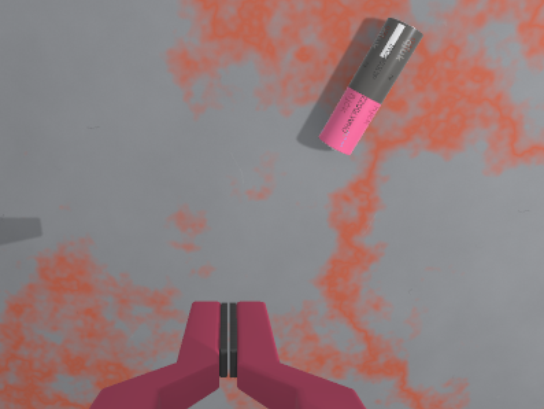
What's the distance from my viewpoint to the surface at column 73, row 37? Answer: 20.7 centimeters
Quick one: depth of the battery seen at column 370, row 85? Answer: 21.1 centimeters
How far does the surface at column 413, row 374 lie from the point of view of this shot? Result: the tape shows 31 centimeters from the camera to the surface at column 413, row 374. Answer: 31 centimeters
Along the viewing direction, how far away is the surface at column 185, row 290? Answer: 27.3 centimeters
